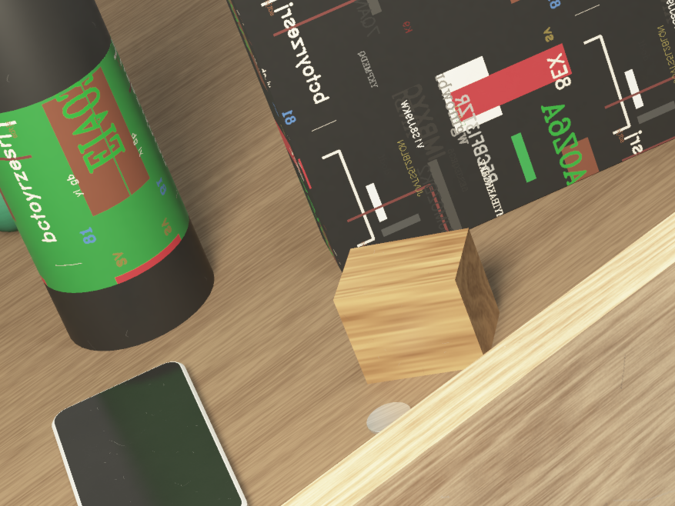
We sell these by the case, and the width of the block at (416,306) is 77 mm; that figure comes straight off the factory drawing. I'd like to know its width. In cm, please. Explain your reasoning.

Physical size = 7.7 cm (your figure)
Answer: 7.7 cm
